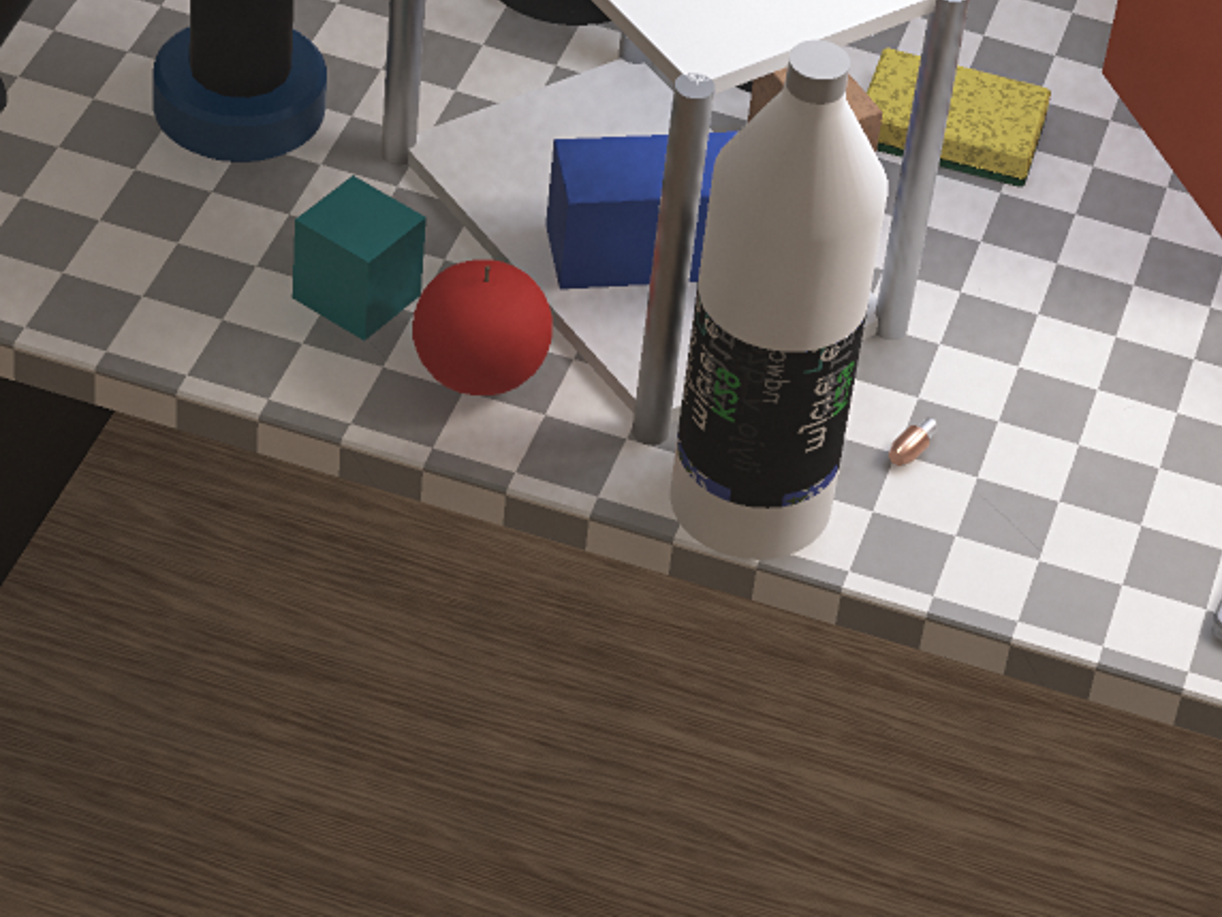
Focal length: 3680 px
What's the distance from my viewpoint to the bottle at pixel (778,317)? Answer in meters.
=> About 1.84m
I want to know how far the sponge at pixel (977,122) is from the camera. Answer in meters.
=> About 2.22m
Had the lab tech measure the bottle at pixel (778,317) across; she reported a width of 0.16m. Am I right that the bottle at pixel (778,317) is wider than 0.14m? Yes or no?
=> Yes
